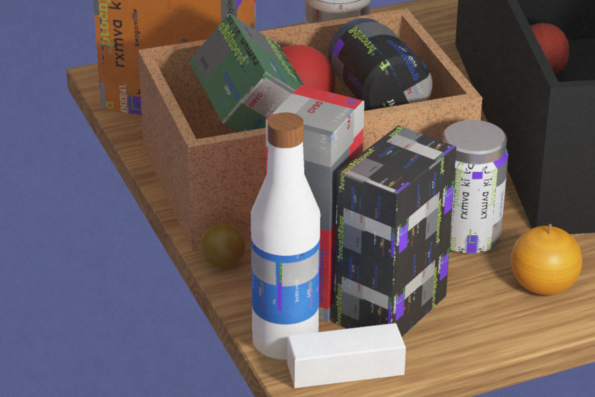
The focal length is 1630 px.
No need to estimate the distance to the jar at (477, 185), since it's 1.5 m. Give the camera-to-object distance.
1.5 m
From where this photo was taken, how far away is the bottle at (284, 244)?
1.4 m
